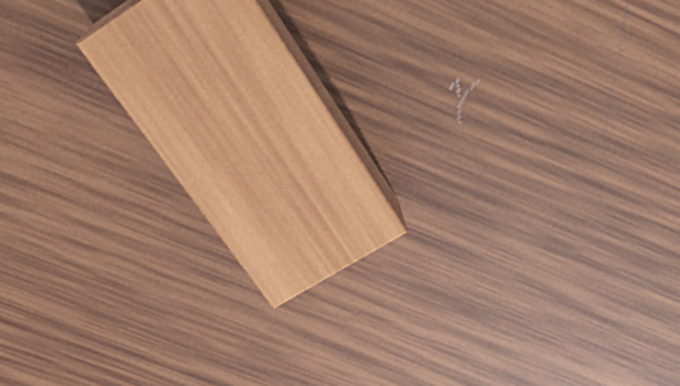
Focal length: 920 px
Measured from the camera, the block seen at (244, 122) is 24 centimeters away.
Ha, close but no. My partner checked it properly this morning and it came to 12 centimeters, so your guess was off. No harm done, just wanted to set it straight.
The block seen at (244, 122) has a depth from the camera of 12 centimeters.
